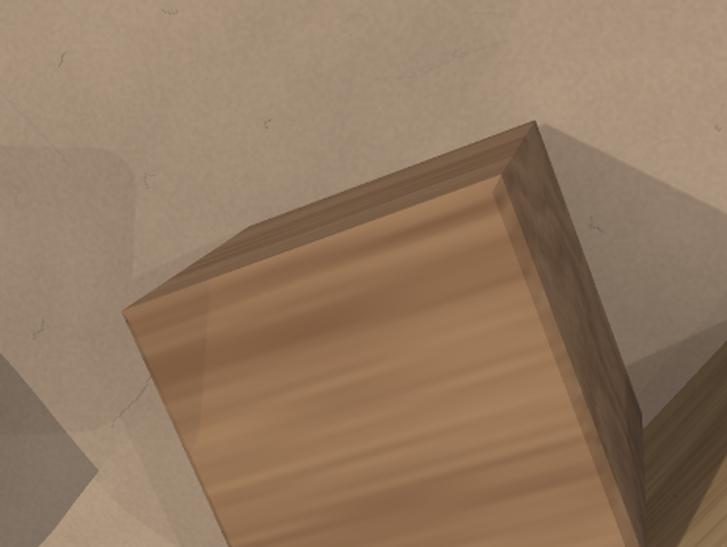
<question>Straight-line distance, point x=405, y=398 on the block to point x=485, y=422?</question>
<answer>0.8 centimeters.</answer>
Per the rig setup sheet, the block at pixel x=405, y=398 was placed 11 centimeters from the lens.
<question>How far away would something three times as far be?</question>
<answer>33 centimeters.</answer>
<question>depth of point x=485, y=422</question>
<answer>10.9 centimeters.</answer>
